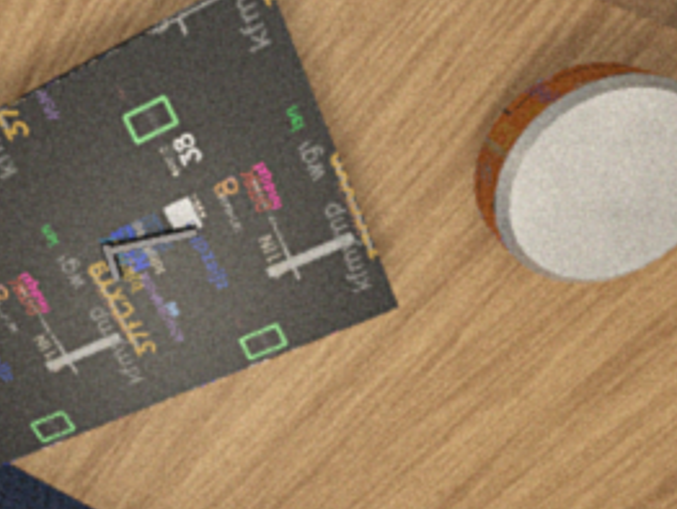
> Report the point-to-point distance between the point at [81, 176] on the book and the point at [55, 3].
2.7 inches
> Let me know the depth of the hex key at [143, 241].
12 inches
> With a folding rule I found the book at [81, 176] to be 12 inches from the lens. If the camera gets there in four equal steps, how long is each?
3 inches
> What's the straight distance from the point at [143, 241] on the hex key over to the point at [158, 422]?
4.8 inches
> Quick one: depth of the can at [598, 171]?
13.1 inches
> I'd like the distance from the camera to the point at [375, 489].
16.9 inches
